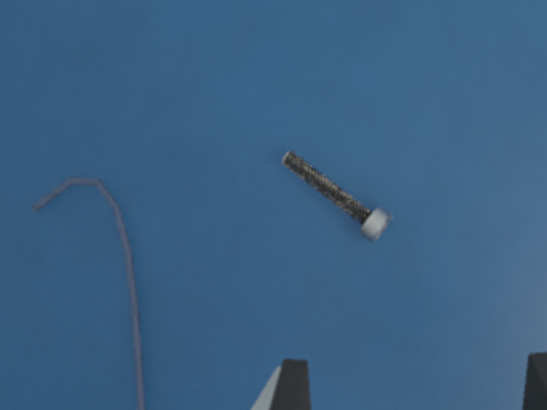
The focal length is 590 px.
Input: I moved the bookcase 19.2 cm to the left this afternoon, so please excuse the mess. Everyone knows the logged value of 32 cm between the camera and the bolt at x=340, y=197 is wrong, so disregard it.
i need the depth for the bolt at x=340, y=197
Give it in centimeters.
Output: 25.2
